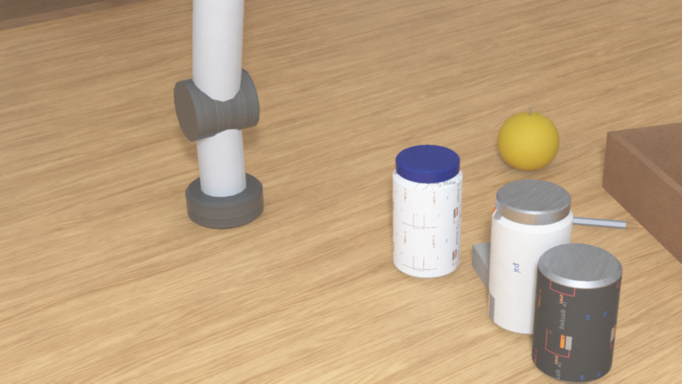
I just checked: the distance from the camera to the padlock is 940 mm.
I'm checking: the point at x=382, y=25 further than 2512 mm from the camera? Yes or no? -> No.
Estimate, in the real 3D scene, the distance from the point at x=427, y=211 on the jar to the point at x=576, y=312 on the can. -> Around 217 mm.
